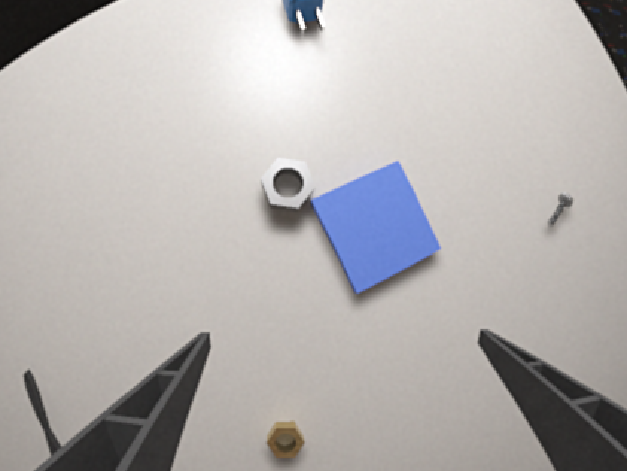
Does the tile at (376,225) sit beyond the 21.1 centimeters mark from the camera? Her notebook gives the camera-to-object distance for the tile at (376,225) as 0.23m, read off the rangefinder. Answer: yes
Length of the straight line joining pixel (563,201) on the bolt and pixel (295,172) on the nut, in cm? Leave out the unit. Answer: 21.6
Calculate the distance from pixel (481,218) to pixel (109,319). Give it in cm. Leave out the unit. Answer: 27.1
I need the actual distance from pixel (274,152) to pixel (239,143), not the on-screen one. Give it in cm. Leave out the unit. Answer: 2.5
